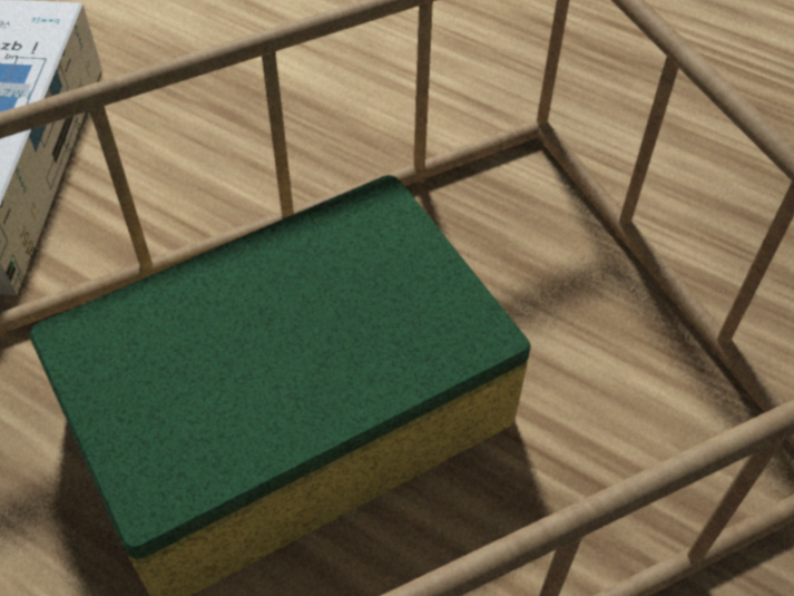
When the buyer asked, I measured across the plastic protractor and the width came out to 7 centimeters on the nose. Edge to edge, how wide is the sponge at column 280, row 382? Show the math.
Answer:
Distance from the camera ~ 24.8 cm
Opposite edges: (91, 471), (471, 269)
Apparent span = sqrt((471 - 91)**2 + (471 - 269)**2) = 430 px
Focal length ~ 990 px
Real span = distance from the camera * apparent span / focal length = 24.8 * 430 / 990 = 10.8 cm
